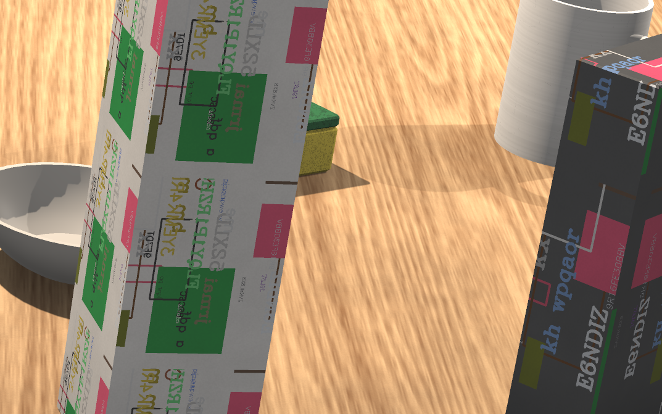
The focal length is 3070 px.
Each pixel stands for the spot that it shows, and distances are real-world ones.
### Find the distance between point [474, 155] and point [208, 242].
51 cm

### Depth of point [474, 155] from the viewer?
173 cm

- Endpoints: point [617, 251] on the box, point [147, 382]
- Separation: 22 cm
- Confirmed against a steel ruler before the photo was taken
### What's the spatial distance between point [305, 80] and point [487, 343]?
29 cm

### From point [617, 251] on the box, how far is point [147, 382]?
22 cm

